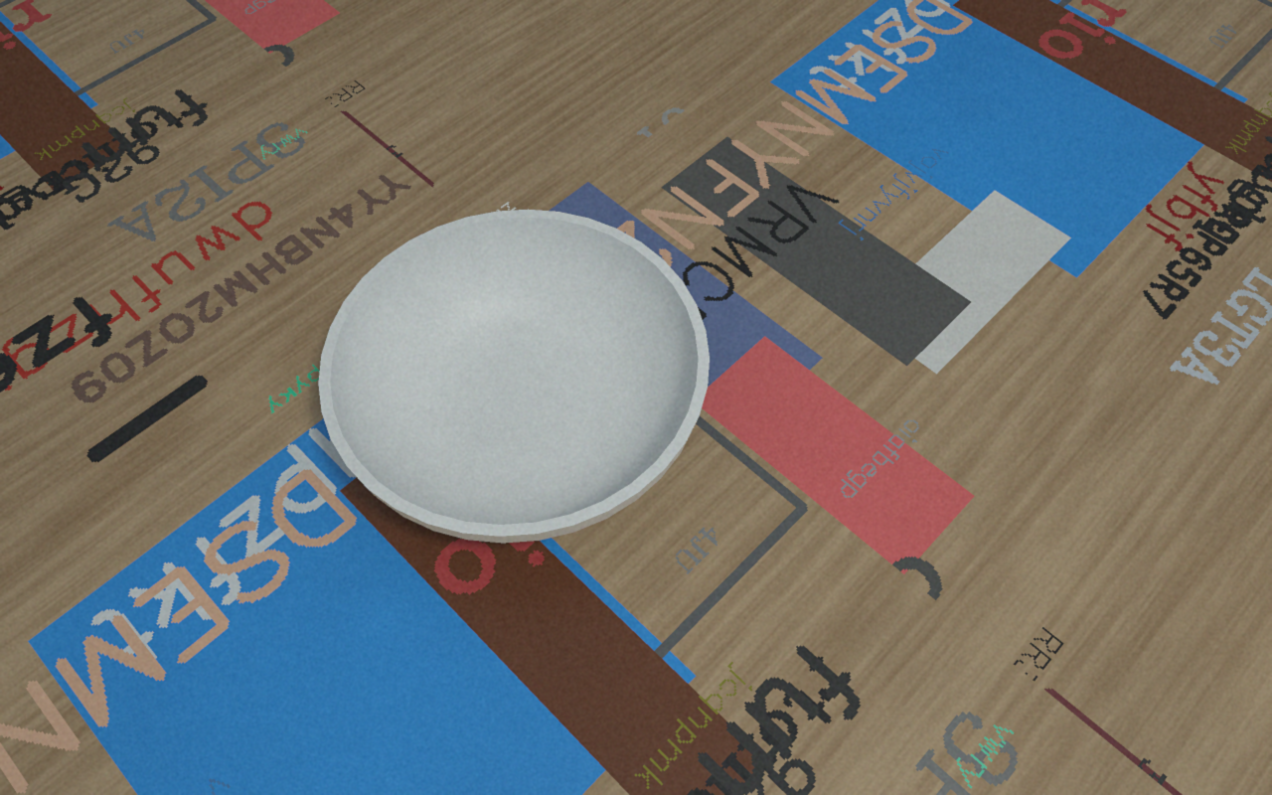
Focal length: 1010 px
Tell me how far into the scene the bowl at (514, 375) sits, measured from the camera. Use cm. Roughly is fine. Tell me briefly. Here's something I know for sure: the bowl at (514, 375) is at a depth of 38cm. According to the information above, 38cm.
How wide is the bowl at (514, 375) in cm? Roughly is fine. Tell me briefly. 13cm wide.
